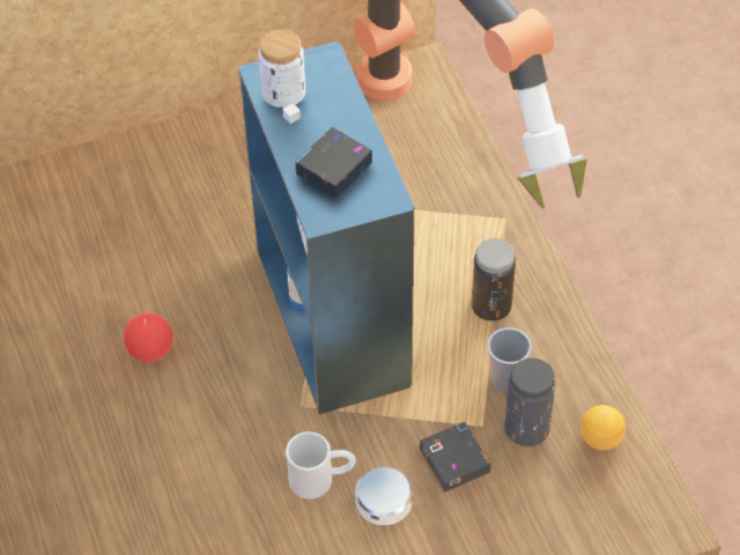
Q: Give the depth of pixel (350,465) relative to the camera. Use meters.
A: About 2.68 metres.
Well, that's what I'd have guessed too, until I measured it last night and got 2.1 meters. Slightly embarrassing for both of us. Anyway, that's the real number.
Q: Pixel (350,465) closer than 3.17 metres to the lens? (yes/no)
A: yes
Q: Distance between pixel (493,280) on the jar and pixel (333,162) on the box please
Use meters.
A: I get 0.34 metres.
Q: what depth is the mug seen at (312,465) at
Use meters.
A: 2.13 metres.
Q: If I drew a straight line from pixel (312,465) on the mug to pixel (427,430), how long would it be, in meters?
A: It comes to 0.15 metres.
